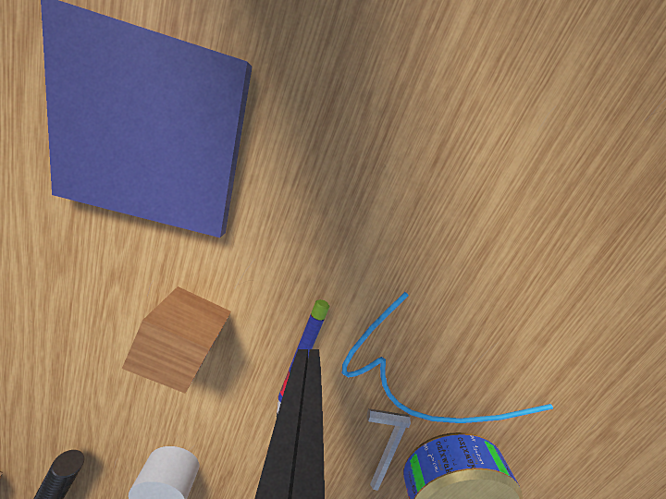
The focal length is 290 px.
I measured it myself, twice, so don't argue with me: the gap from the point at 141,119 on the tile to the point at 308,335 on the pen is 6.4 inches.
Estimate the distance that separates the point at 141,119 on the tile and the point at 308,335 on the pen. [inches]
I get 6.4 inches.
